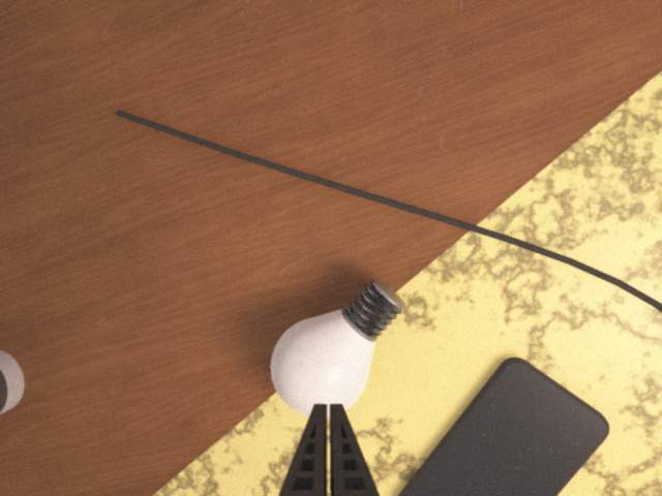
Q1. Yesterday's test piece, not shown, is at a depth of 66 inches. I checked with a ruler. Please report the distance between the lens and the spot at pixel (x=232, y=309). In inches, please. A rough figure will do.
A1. About 13 inches.

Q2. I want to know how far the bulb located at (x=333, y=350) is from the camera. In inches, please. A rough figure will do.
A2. Close to 11 inches.

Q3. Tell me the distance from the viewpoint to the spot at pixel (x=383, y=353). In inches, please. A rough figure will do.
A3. Somewhere near 13 inches.

